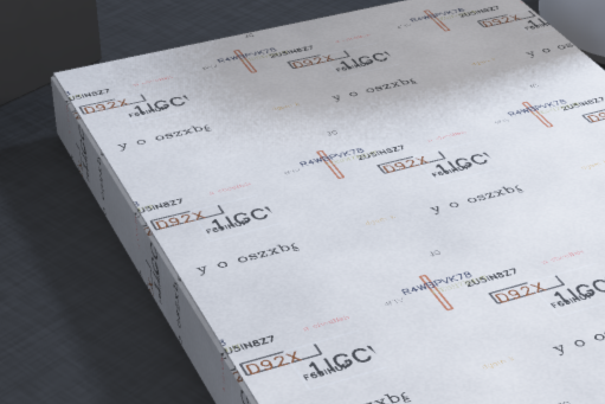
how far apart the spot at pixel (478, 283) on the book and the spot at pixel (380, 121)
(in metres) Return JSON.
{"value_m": 0.076}
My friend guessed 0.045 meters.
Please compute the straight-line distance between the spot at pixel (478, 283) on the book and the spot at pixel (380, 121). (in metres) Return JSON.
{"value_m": 0.076}
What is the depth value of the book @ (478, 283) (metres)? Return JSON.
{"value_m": 0.384}
